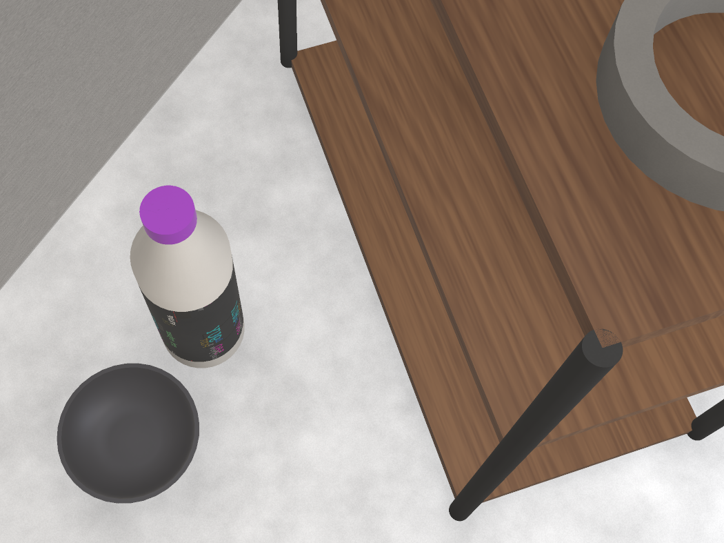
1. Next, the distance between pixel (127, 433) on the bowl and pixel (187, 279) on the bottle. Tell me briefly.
About 0.166 metres apart.
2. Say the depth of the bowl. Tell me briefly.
Roughly 0.674 metres.
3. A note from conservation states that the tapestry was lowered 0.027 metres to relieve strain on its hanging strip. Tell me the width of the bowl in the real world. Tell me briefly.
Close to 0.095 metres.
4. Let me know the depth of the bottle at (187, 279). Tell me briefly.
Roughly 0.562 metres from the viewpoint.
